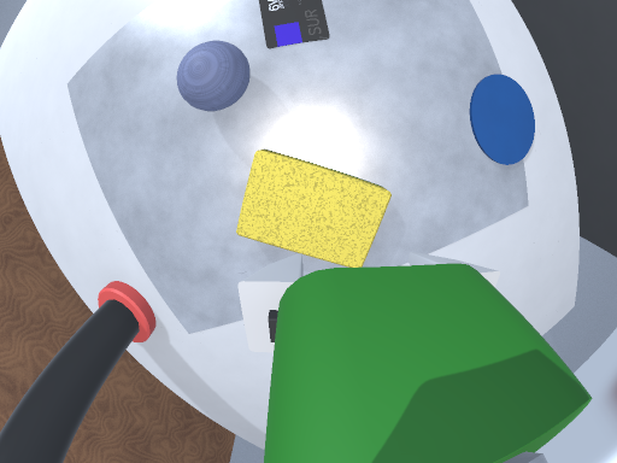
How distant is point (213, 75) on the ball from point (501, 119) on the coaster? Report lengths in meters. 0.257 m
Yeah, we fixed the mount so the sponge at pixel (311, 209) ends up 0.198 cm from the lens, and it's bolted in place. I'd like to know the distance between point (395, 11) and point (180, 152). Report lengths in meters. 0.236 m
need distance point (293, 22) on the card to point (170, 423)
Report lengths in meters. 0.698 m
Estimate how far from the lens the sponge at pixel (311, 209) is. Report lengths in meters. Roughly 0.198 m. The 0.198 cm figure must have the wrong number or unit.
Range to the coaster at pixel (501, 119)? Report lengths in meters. 0.184 m
